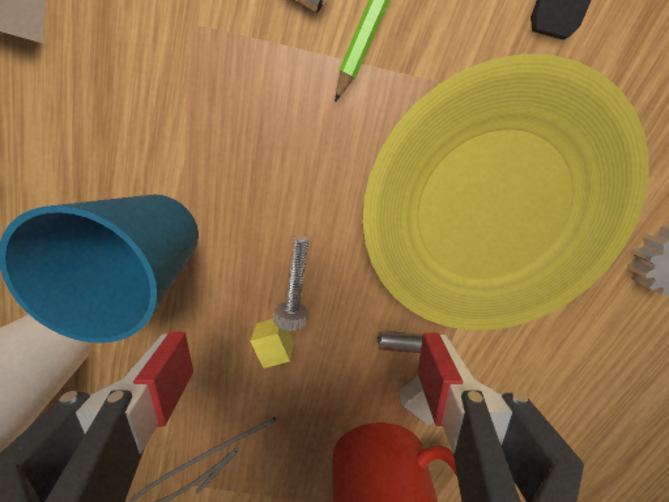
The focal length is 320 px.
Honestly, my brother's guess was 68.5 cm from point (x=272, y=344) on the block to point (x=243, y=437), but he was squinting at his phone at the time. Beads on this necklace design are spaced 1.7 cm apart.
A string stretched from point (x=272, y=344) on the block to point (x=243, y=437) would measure 12.1 cm.
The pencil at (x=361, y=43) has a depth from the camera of 17.1 cm.
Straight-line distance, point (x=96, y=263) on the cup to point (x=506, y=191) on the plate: 25.6 cm.
